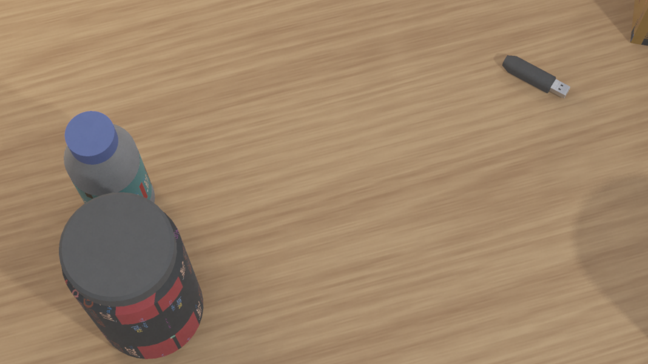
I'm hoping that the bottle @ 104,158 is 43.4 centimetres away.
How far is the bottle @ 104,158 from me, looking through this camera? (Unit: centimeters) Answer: 68.2 centimetres
